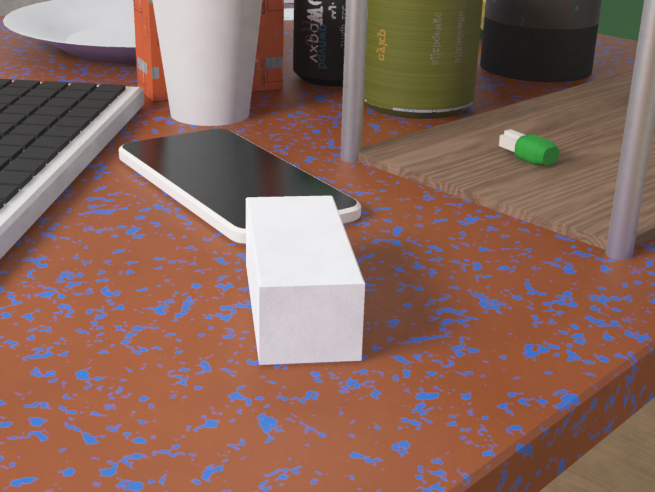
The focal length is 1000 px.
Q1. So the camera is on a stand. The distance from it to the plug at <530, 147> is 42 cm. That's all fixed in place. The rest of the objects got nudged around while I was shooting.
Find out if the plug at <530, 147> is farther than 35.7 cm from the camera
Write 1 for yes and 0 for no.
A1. 1

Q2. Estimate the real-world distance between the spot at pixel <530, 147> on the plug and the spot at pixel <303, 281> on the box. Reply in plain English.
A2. It comes to 18.6 cm.

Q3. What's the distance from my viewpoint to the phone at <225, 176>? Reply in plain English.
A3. That's 39.4 cm.

